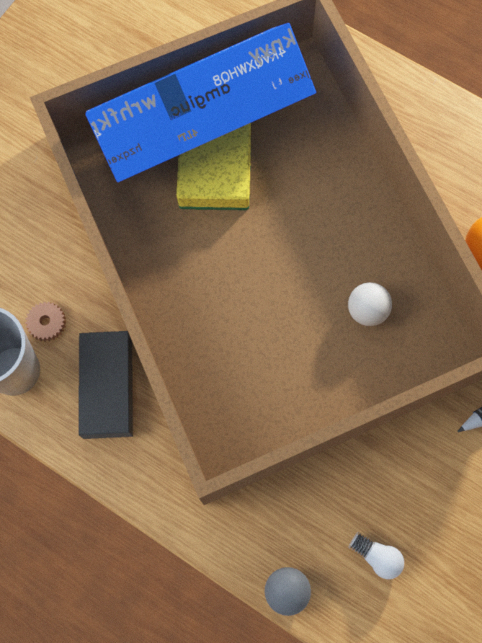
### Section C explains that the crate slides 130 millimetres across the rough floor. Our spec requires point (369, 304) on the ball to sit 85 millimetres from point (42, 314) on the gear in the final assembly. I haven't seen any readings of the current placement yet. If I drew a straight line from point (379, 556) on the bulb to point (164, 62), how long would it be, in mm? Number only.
493

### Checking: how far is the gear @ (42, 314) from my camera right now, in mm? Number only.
837

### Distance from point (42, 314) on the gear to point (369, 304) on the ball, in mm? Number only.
304

